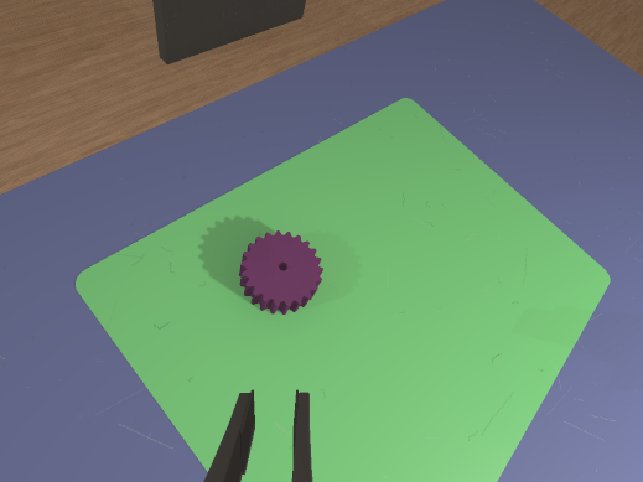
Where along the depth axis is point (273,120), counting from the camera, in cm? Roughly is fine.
Around 31 centimeters.

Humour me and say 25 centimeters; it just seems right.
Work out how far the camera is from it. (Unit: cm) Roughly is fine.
About 31 centimeters.

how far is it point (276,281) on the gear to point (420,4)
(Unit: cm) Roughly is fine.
Just about 247 centimeters.

